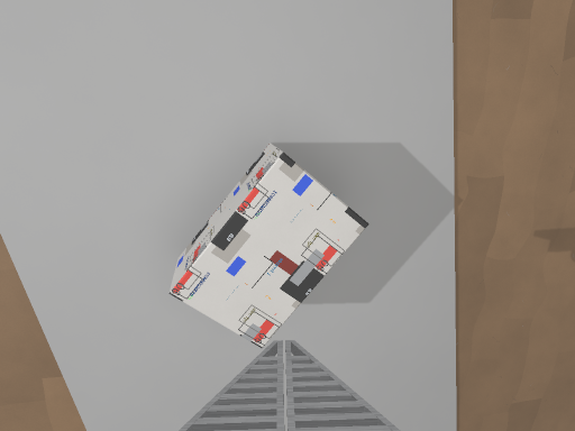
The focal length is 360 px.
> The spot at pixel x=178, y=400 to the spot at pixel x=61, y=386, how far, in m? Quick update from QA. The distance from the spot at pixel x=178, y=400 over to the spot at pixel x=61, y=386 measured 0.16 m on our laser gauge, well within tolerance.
The answer is 0.16 m.
